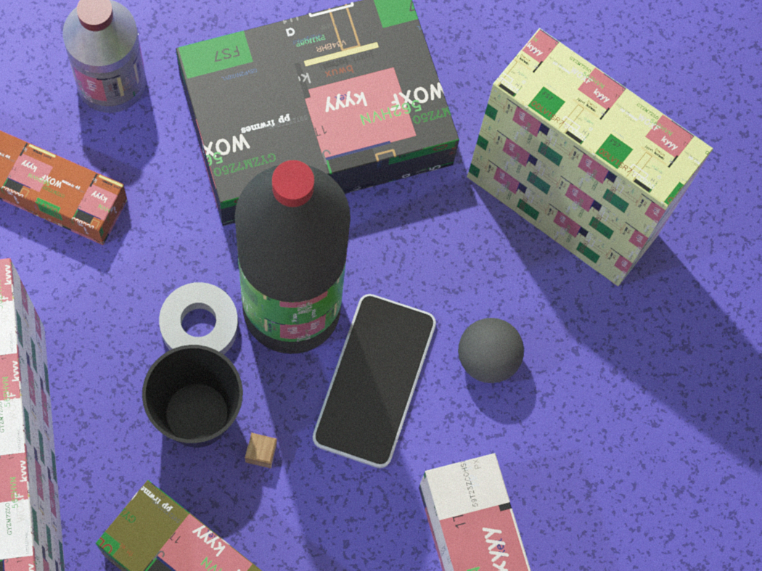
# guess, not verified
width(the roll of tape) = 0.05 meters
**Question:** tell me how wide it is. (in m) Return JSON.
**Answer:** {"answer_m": 0.07}

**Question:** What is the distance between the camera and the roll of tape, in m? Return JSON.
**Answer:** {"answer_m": 1.48}

